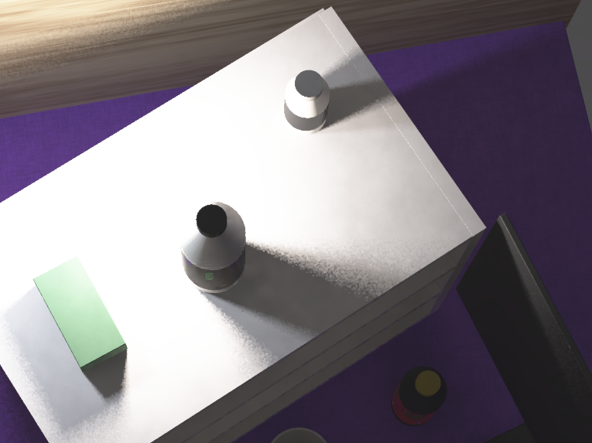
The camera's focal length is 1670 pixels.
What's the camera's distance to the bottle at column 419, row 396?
2.04 m
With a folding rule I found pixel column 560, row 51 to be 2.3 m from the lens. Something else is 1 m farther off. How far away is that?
3.3 m
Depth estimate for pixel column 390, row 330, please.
2.18 m
